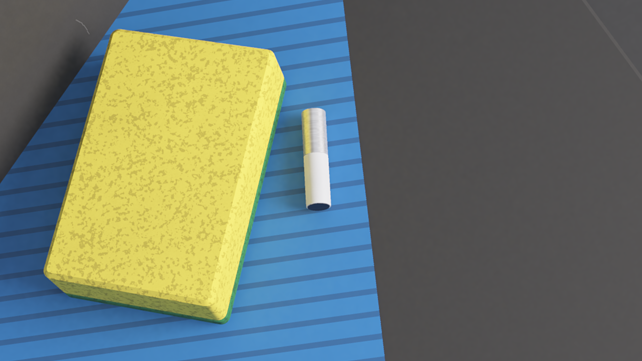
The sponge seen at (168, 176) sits 633 mm from the camera.
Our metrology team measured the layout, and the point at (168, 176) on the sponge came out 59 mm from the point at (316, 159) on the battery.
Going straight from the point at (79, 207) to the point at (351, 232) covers 106 mm.
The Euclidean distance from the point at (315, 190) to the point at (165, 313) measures 76 mm.
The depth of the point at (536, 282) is 578 mm.
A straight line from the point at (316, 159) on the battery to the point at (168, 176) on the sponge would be 59 mm long.
